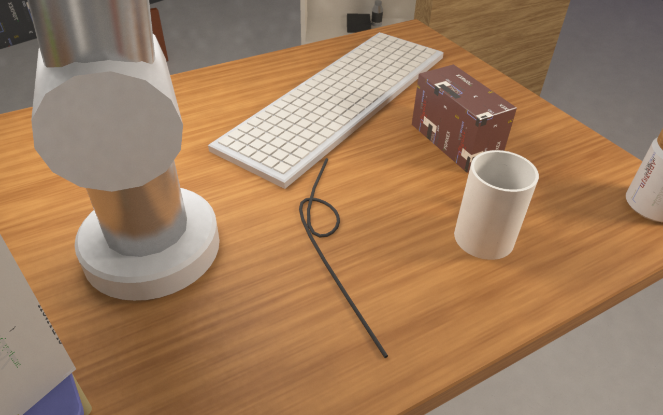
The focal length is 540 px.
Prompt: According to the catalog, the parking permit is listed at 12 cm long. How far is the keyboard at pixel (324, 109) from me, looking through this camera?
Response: 77 cm, roughly.

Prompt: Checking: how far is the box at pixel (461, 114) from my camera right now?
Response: It's about 66.8 cm away.

